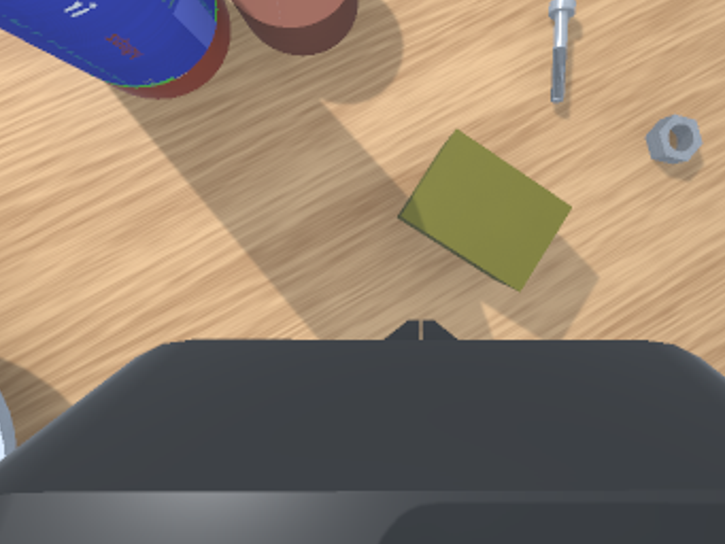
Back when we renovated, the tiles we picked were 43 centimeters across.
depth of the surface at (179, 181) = 18 centimeters
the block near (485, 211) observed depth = 14 centimeters
